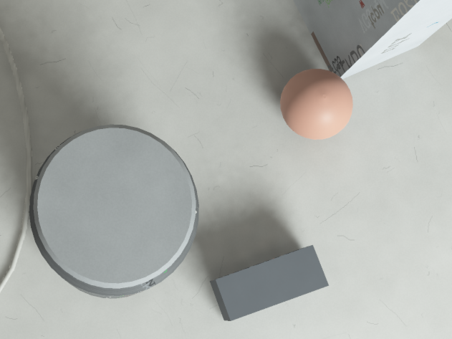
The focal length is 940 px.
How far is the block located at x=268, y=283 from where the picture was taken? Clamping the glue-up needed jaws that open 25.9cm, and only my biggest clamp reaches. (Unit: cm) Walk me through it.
Real size ≈ 2.4 cm
Endpoints: (261, 262), (276, 304)
Size in pixels = sqrt((276 - 261)^2 + (304 - 262)^2) = 45 px
Distance from the camera = focal length * real size / size in pixels = 940 * 2.4 / 45 = 50.1 cm
